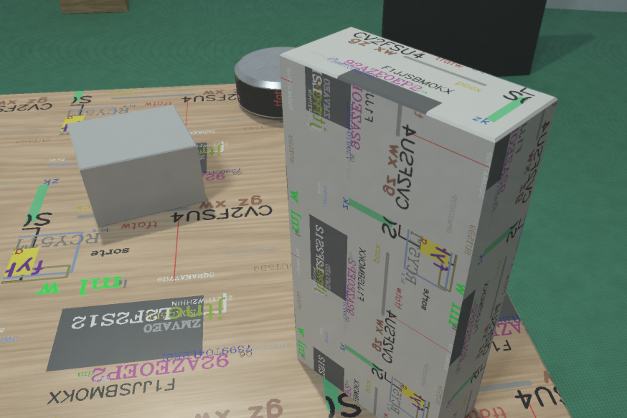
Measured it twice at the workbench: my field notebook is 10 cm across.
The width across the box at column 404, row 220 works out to 9.6 cm.
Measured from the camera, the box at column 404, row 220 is 21.2 cm away.
